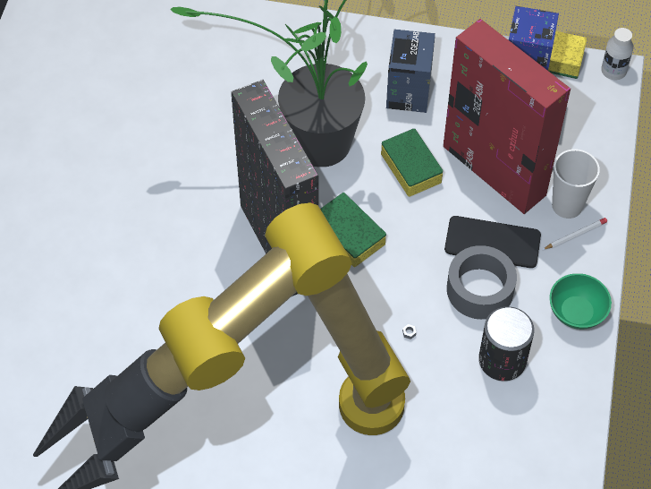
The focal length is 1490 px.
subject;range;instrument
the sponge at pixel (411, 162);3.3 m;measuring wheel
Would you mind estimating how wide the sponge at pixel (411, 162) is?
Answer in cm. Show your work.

Distance = 330.0 cm (from the question)
Endpoints: (393, 174), (429, 150)
Apparent span = √((429 - 393)² + (174 - 150)²) = 43 px
Real span = distance × apparent span / focal length = 330.0 × 43 / 1490 = 9.5 cm
